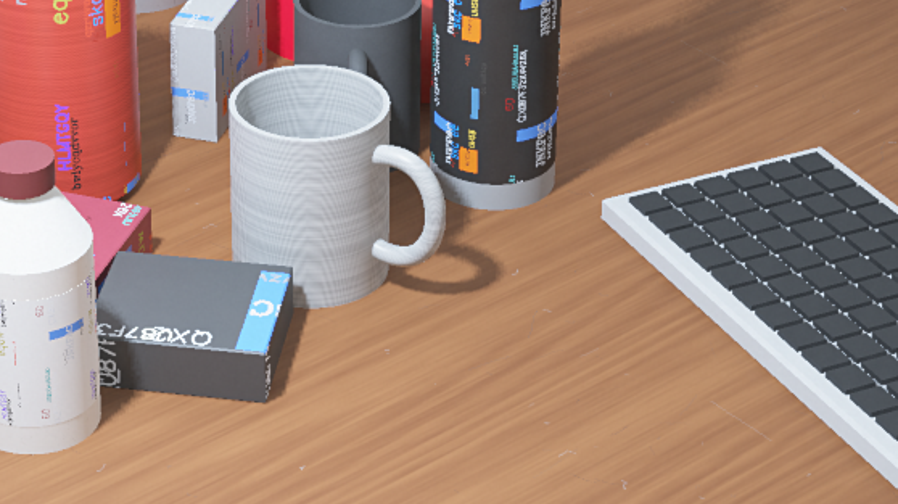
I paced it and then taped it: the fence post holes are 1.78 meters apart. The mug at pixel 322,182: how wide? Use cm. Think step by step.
Distance from the camera ~ 132.8 cm
Opposite edges: (230, 187), (438, 183)
Span in the image = sqrt((438 - 230)**2 + (187 - 183)**2) = 208 px
Focal length ~ 2770 px
Physical span = distance from the camera * span in the image / focal length = 132.8 * 208 / 2770 = 10.0 cm
